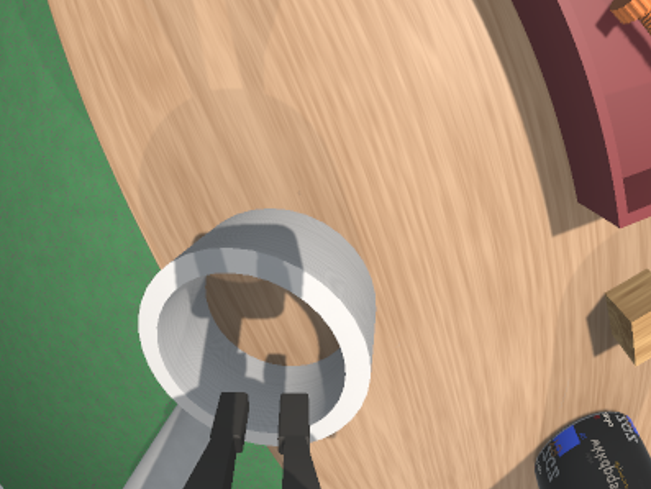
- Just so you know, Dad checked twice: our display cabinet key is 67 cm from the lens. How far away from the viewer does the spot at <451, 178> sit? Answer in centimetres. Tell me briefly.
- About 15 cm from the camera.
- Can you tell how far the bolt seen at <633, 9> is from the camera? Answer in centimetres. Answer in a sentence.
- I'd say 9 cm.
